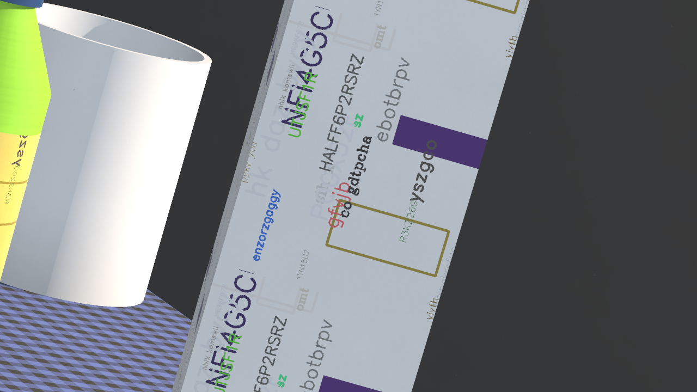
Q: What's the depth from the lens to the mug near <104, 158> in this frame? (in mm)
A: 1173 mm.
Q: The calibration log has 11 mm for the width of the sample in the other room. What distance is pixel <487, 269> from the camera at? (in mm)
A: 3466 mm.
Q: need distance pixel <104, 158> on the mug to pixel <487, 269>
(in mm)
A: 2309 mm.
